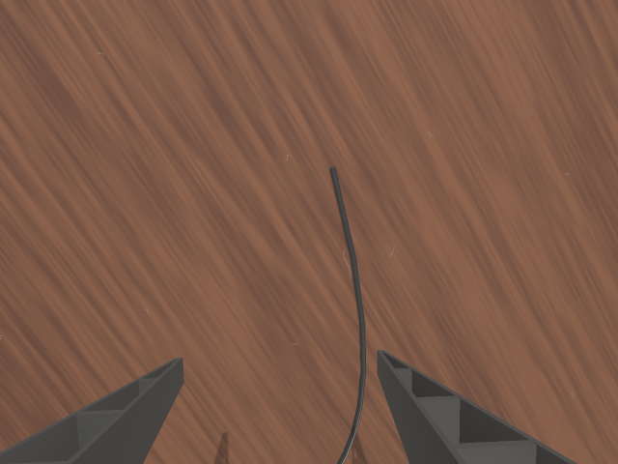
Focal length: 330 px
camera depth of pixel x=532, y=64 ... 220 millimetres
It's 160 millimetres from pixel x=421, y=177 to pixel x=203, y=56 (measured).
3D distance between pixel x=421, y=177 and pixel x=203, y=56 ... 160 millimetres
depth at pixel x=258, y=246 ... 221 millimetres
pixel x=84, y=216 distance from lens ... 212 millimetres
